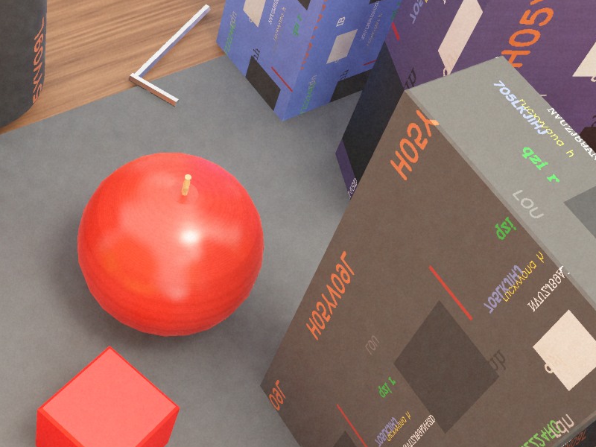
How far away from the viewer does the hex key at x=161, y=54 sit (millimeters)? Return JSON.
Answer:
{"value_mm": 490}
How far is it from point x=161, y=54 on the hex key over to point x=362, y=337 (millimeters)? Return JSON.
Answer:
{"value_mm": 244}
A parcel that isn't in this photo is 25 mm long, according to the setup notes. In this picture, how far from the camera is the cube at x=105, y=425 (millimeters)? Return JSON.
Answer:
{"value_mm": 326}
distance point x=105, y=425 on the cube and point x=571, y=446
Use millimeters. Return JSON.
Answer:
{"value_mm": 169}
